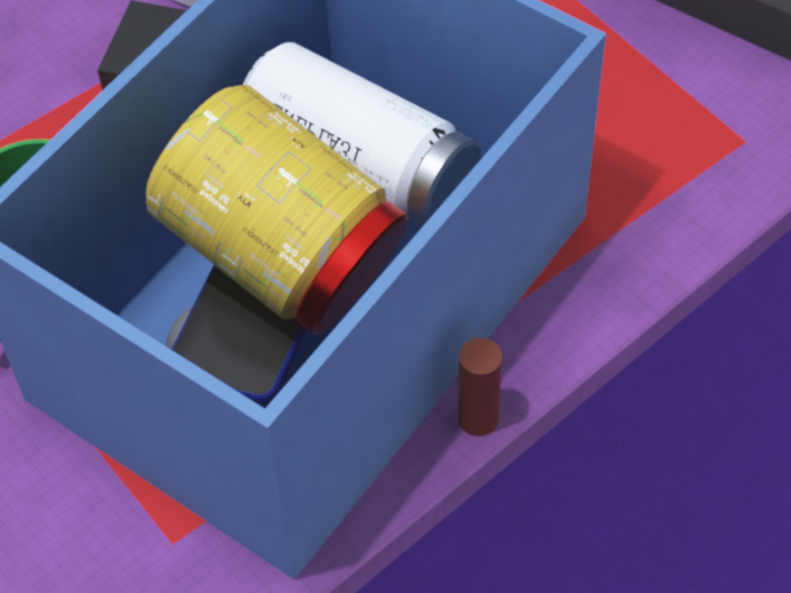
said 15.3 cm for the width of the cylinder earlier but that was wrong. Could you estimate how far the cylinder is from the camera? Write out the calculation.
Physical span ≈ 2.2 cm
Endpoints: (458, 386), (499, 387)
Span in pixels = √((499 − 458)² + (387 − 386)²) = 41 px
Focal length ≈ 1690 px
Distance from the camera = focal length × physical span ÷ span in pixels = 1690 × 2.2 ÷ 41 = 90.7 cm
